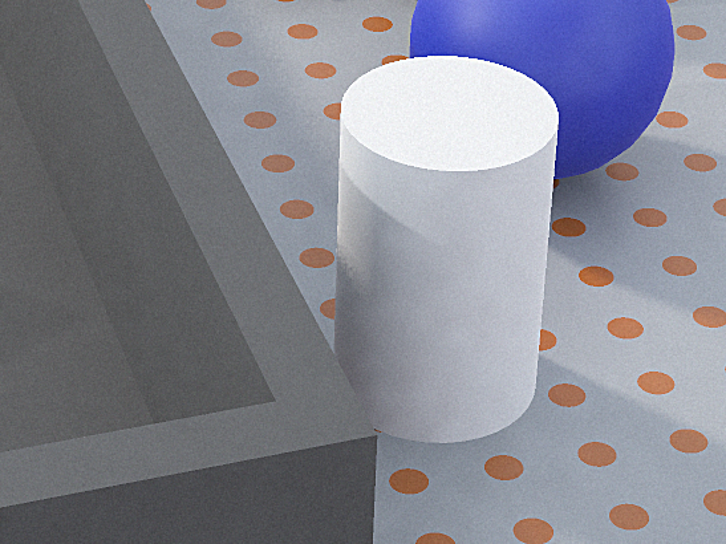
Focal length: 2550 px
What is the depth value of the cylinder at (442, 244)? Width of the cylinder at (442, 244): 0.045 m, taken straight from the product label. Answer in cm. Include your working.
Real size ≈ 4.5 cm (from the question)
Edge pixels: (337, 243), (546, 255)
Apparent size = sqrt((546 - 337)^2 + (255 - 243)^2) = 209 px
Depth = focal length * real size / apparent size = 2550 * 4.5 / 209 = 54.9 cm
